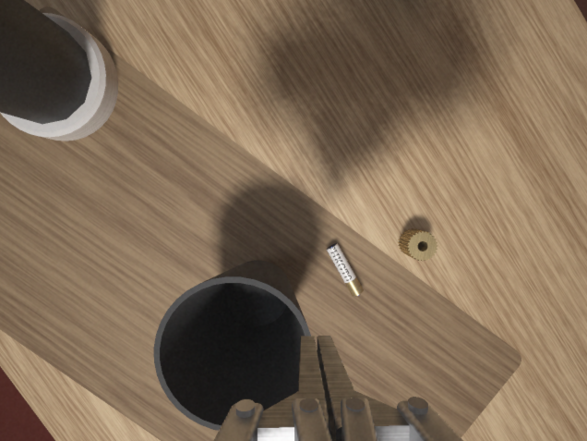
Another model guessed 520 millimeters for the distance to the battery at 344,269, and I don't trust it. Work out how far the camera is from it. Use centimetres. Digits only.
25.7
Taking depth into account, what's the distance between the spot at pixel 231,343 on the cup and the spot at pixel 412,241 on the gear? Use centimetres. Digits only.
15.2
